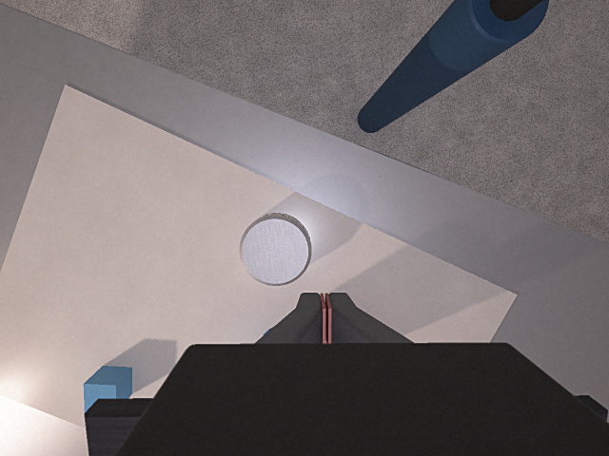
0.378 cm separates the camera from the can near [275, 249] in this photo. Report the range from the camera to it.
0.378 cm can't be right. It looks like about 0.378 m.
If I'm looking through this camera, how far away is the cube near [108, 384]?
0.397 m.
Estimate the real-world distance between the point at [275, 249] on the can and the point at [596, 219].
1.266 m.
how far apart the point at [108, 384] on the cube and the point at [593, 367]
0.634 m.
